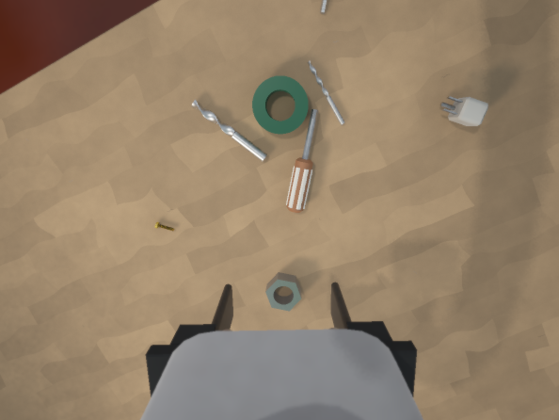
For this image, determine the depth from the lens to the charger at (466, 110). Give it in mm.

343 mm

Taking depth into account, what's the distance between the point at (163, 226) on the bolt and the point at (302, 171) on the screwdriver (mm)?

182 mm

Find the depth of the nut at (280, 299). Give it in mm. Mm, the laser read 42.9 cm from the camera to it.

429 mm

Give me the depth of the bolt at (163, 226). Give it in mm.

418 mm

